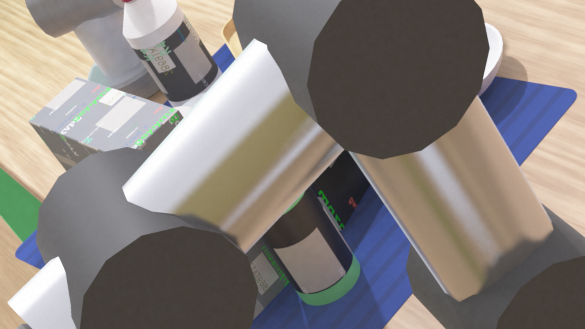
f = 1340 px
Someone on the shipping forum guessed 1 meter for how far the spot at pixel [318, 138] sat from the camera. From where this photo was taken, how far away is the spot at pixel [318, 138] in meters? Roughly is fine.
0.72 meters
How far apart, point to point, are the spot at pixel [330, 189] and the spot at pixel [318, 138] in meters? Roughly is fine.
0.48 meters
